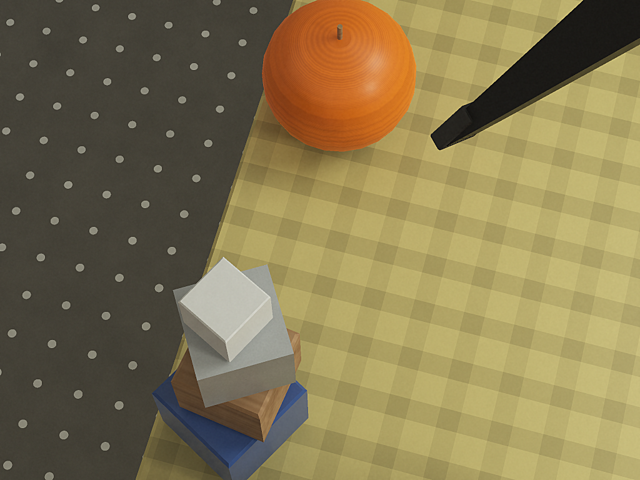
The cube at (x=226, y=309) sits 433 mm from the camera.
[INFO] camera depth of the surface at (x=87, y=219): 1334 mm.
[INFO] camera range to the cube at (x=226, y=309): 433 mm.
